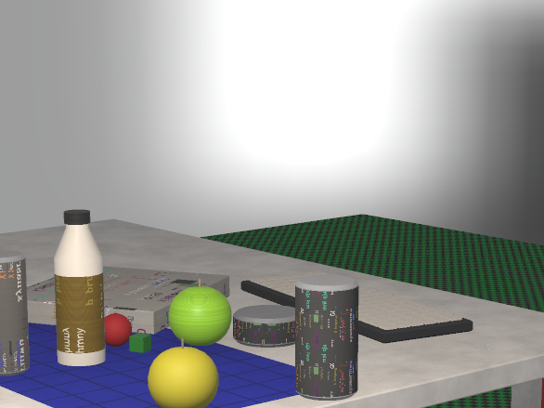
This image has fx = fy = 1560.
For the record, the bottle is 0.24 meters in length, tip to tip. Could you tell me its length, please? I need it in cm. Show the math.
True span = 24.0 cm (from the question)
There's nothing to calculate: the length is 24.0 cm.
